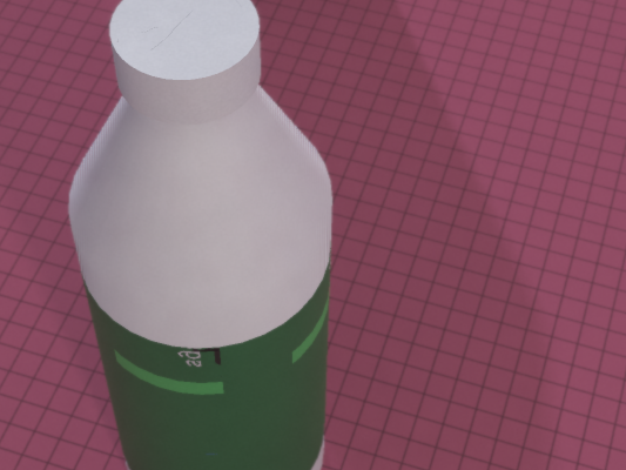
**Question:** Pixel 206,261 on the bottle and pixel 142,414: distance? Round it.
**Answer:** 7 cm.

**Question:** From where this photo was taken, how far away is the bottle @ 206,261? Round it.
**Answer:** 28 cm.

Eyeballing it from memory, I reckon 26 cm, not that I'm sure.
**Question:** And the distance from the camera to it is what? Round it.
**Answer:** 28 cm.

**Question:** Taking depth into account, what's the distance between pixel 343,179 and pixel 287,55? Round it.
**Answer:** 7 cm.

